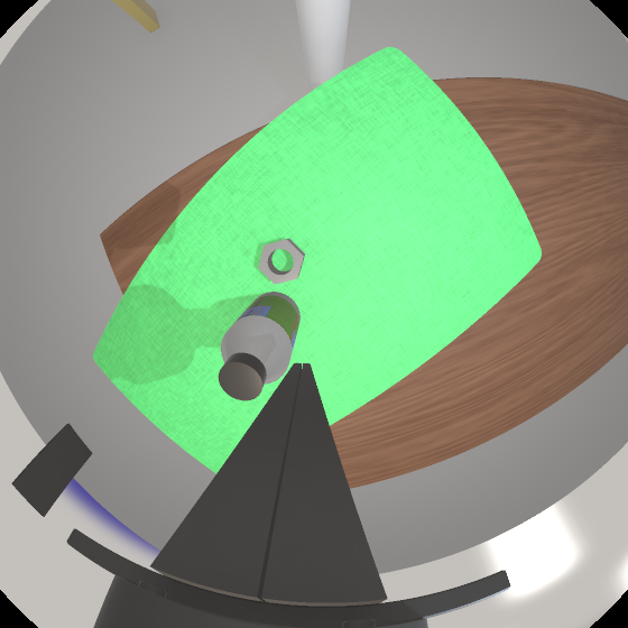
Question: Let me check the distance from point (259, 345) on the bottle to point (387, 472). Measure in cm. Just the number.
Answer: 33.8

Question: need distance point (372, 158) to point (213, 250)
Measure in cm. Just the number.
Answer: 18.8

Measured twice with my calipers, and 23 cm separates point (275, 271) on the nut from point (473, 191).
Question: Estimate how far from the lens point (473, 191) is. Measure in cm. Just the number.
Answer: 22.1

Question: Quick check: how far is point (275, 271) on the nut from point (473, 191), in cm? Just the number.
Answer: 23

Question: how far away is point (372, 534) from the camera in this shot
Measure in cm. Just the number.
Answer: 184.4

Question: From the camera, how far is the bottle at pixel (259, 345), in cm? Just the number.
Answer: 17.5

